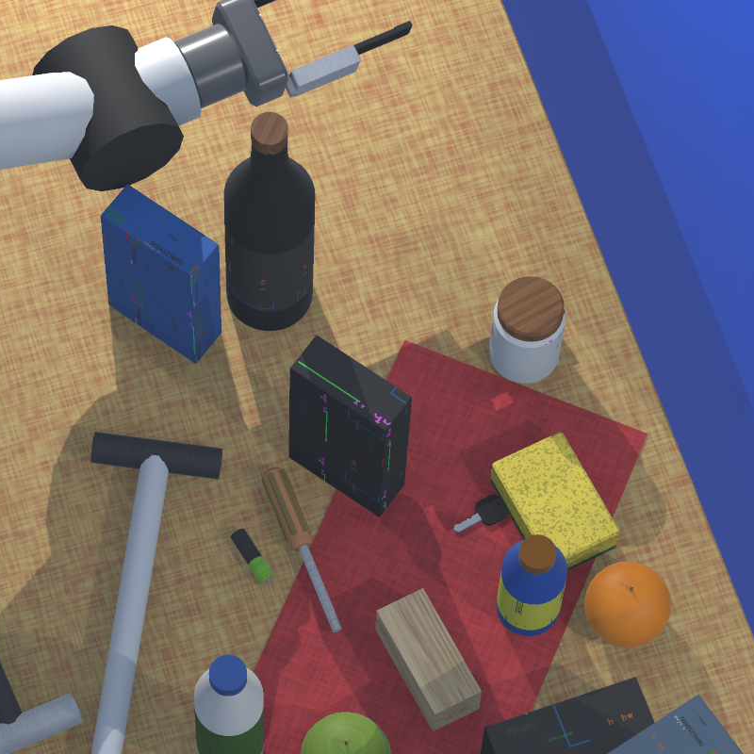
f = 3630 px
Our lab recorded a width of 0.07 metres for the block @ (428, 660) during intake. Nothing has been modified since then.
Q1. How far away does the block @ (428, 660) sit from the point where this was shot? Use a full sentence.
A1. The distance from the camera to the block @ (428, 660) is 4.14 metres.

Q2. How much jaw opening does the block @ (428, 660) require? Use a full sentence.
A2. Measured across, the block @ (428, 660) comes to 0.07 metres.

